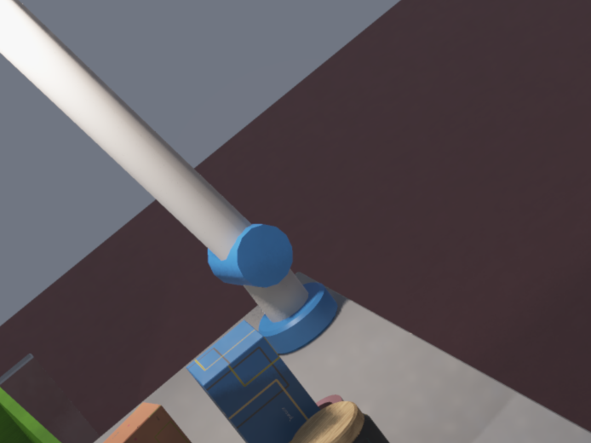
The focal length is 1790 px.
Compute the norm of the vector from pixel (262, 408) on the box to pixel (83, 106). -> Approx. 0.47 m.
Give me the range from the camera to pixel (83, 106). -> Approx. 1.95 m.
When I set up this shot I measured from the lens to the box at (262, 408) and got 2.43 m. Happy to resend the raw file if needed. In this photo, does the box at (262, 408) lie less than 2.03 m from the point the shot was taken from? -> Nope.
